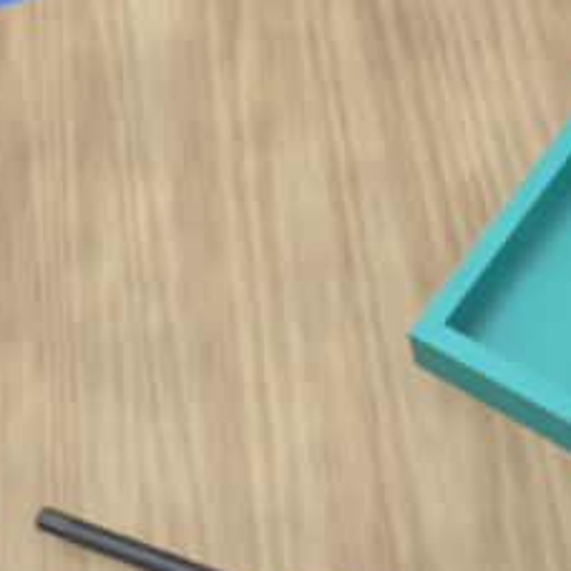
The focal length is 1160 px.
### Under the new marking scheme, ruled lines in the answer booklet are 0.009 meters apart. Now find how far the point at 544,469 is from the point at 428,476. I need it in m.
0.029 meters

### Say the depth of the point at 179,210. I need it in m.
0.362 meters

